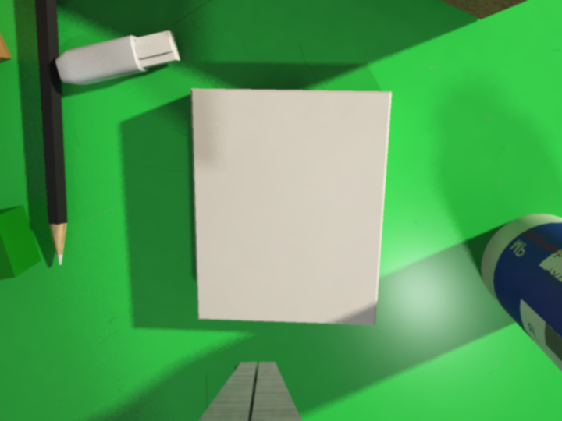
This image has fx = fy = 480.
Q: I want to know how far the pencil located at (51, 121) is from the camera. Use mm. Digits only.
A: 207
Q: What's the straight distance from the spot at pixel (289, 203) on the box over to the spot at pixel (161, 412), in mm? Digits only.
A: 139
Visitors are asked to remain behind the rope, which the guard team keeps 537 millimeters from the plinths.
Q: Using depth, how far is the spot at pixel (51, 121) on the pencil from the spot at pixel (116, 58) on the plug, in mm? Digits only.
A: 42
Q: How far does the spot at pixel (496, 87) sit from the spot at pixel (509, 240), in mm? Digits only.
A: 66
